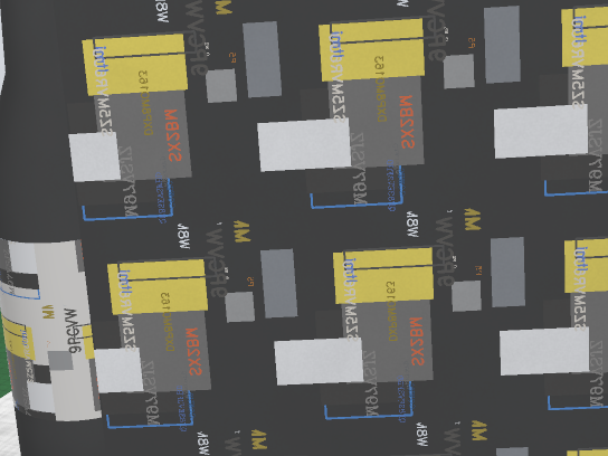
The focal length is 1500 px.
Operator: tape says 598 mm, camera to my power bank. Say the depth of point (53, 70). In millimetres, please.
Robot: Roughly 568 mm.
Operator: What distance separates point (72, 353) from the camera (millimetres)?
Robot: That's 587 mm.
